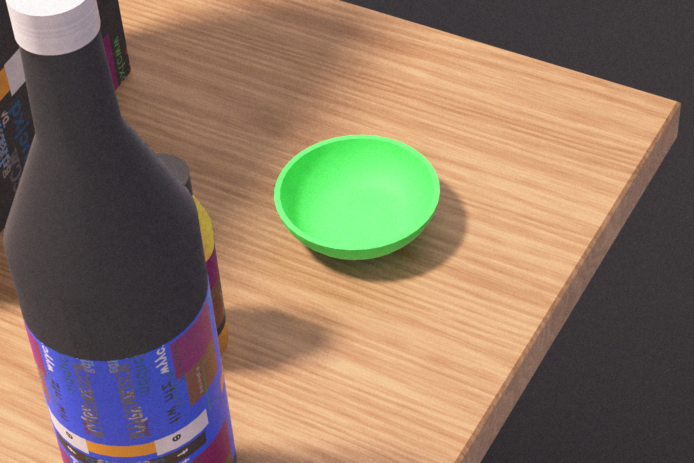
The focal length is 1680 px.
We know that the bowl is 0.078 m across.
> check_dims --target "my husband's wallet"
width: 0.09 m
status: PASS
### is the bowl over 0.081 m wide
no

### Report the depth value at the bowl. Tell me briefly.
The depth is 0.828 m.

